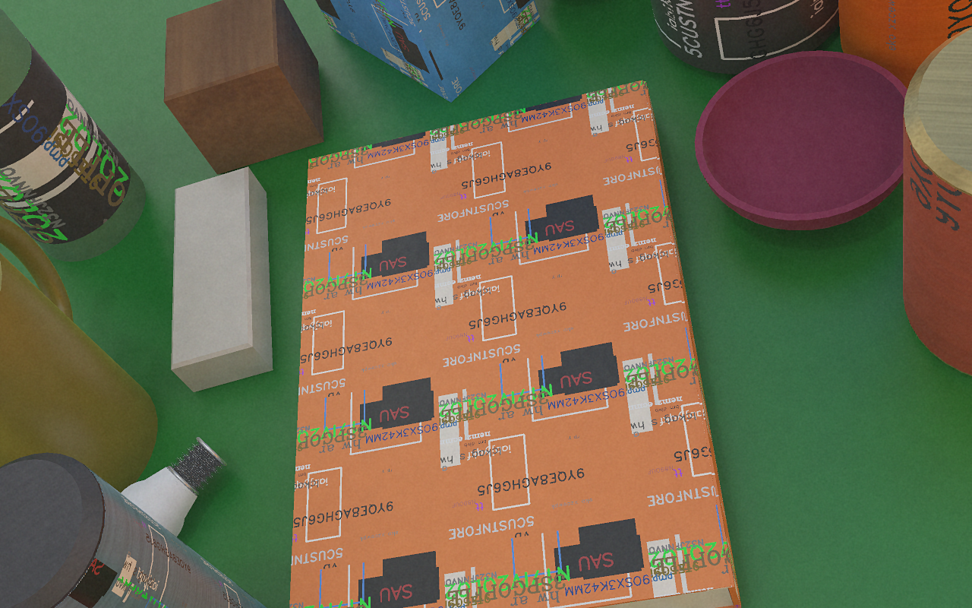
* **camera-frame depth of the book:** 0.45 m
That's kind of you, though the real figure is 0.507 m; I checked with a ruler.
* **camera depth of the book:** 0.507 m
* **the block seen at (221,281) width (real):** 0.046 m
